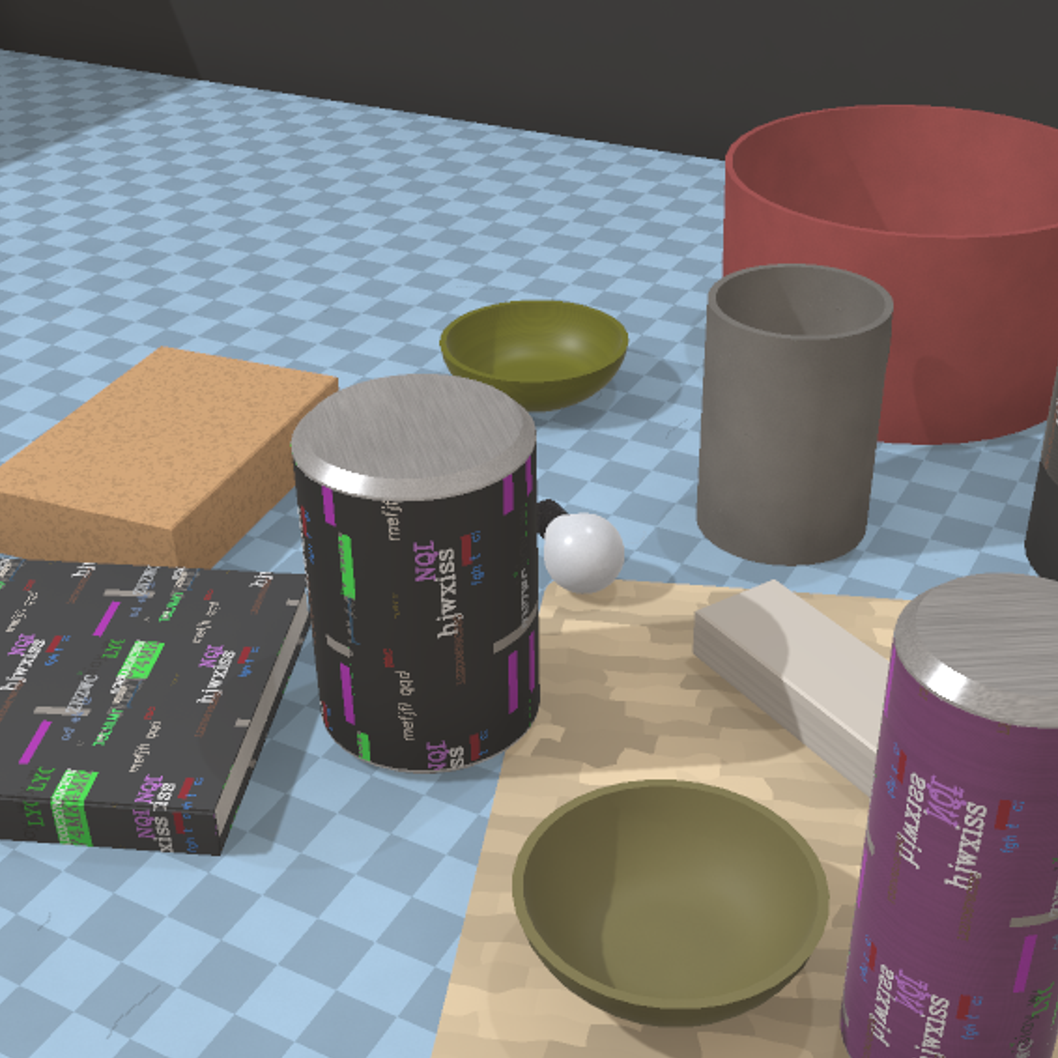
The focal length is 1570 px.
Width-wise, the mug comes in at 0.065 meters.
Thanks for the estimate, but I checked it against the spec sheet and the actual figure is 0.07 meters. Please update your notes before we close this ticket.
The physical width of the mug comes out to 0.07 meters.
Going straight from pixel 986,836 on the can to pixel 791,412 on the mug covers 0.274 meters.
